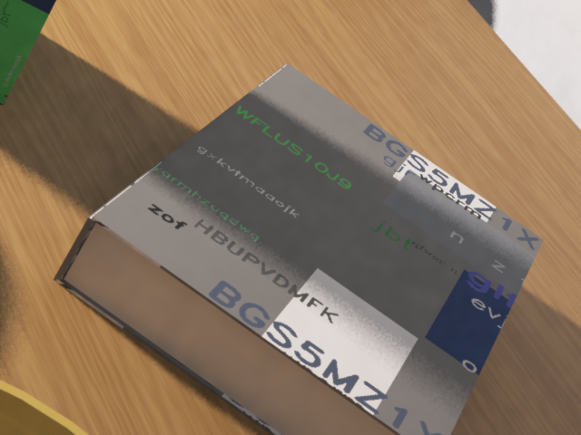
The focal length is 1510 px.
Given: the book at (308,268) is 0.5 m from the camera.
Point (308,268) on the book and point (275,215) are 0.027 m apart.
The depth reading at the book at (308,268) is 0.5 m.
